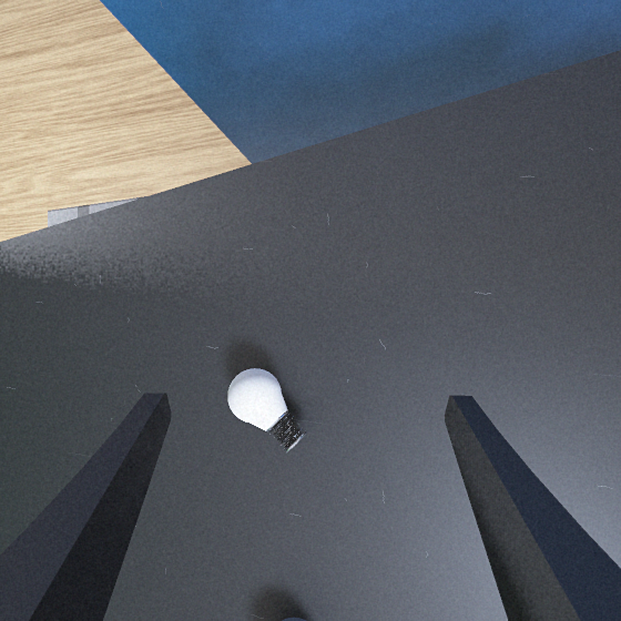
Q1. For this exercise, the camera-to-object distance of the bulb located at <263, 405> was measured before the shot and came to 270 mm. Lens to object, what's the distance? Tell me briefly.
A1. Relative to the camera, the bulb located at <263, 405> sits at a depth of 270 mm.

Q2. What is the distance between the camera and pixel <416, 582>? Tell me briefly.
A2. Along the camera's viewing axis, pixel <416, 582> is 274 mm out.

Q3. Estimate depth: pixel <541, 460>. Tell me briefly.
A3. Pixel <541, 460> sits 259 mm from the camera.

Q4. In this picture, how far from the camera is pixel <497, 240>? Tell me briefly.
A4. The distance between the lens and pixel <497, 240> is 271 mm.

